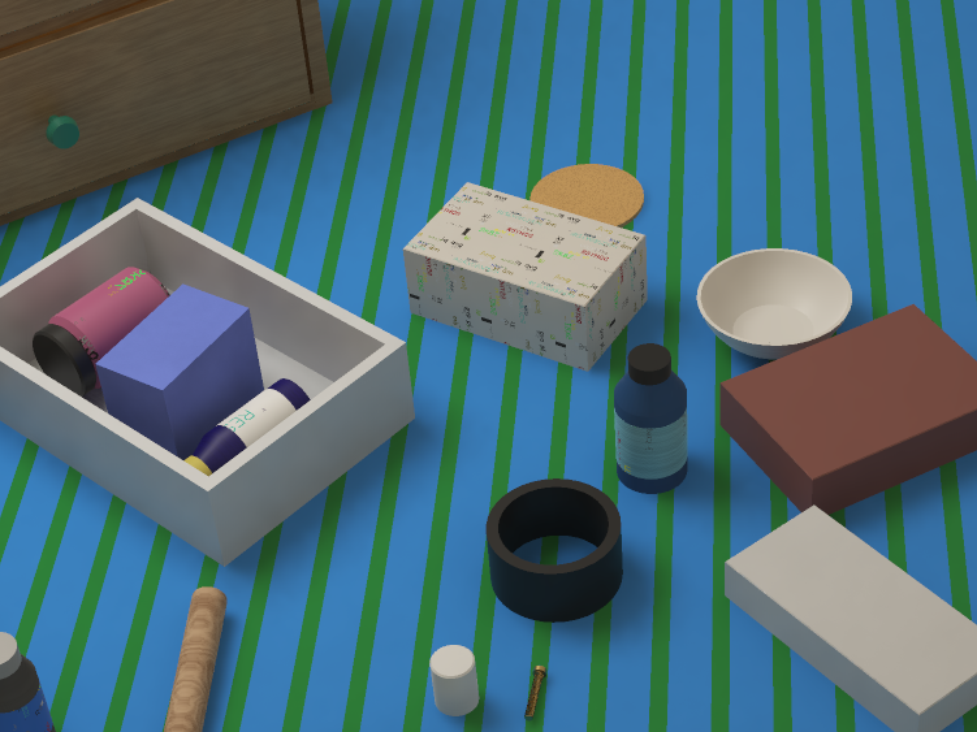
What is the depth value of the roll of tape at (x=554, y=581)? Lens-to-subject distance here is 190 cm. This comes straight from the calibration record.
190 cm
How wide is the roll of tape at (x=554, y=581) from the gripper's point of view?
About 12 cm
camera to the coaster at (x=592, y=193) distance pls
About 238 cm
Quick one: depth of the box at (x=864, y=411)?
About 202 cm
